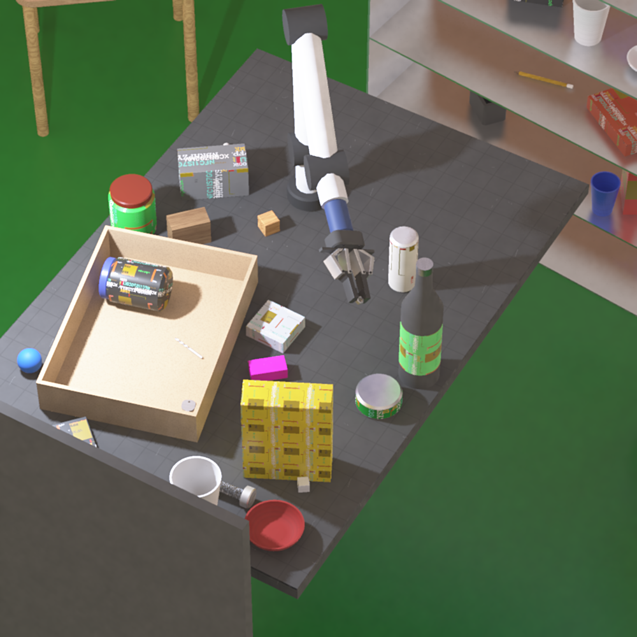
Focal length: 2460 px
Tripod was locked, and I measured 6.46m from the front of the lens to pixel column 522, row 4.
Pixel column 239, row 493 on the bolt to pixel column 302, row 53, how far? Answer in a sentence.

A string stretched from pixel column 239, row 493 on the bolt to pixel column 302, row 53 would measure 0.97m.

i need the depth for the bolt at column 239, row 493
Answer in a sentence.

The range from the camera to the bolt at column 239, row 493 is 5.08m.

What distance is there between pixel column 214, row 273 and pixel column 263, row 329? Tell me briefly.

Straight-line distance, pixel column 214, row 273 to pixel column 263, row 329: 0.22m.

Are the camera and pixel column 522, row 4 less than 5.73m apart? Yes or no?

No

